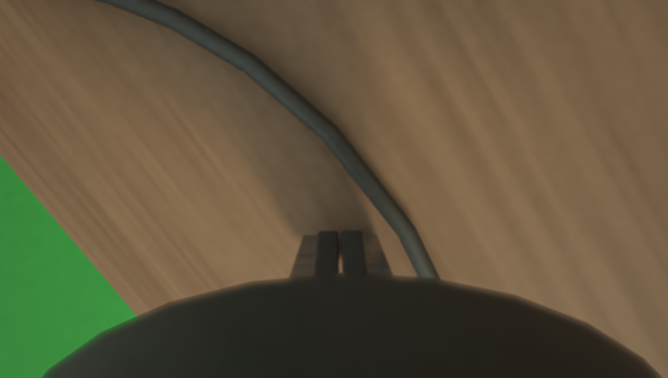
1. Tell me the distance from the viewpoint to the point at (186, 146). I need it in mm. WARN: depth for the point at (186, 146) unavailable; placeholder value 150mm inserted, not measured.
about 113mm
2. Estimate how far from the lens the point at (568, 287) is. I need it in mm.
about 97mm
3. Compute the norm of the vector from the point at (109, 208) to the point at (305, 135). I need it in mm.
about 81mm
